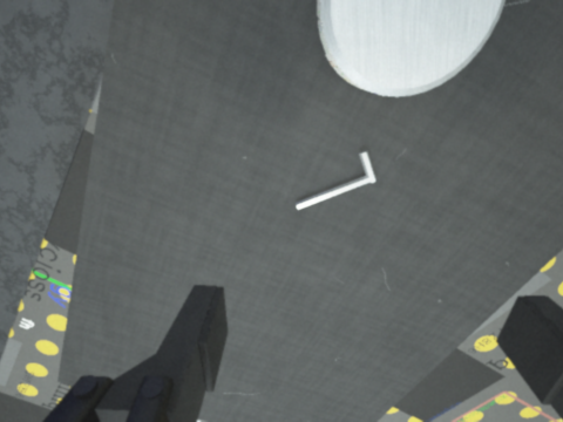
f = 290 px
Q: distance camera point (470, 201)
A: about 8 inches
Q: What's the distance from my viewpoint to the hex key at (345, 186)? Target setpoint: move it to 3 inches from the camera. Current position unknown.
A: about 8 inches
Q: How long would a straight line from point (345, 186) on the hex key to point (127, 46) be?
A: about 6 inches
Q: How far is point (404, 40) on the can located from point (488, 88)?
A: about 3 inches
